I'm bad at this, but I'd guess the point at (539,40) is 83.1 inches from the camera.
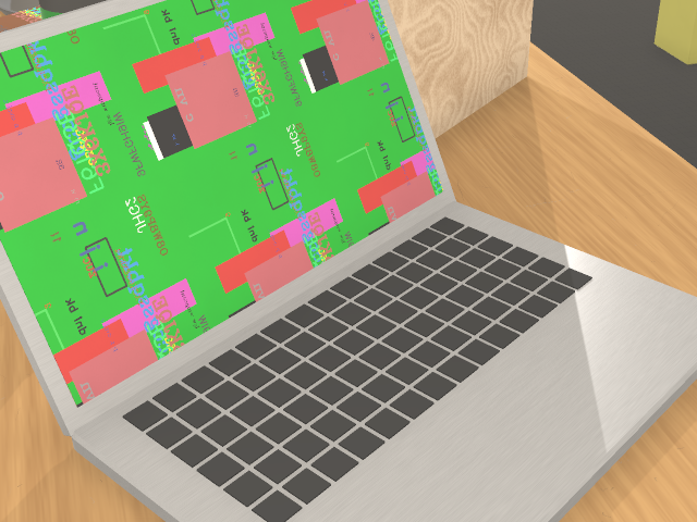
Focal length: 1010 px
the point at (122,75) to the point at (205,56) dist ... 2.1 inches.
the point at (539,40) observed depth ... 107.6 inches.
